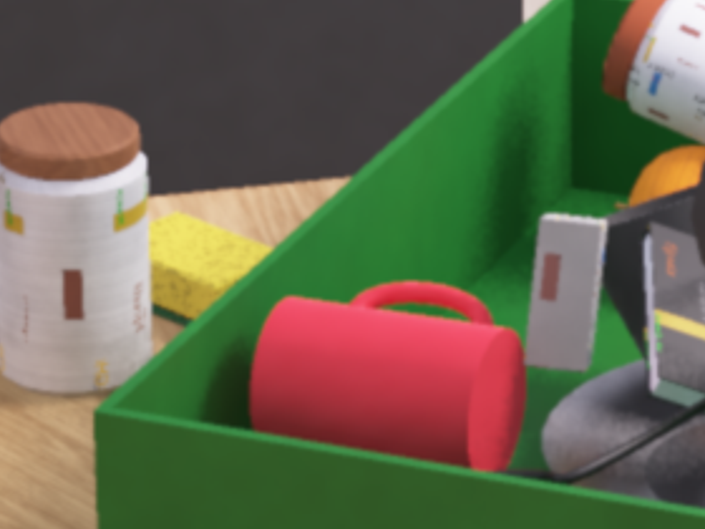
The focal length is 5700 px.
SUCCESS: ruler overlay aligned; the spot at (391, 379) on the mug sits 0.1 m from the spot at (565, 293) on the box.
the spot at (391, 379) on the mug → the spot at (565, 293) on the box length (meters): 0.1
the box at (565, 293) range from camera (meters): 2.8
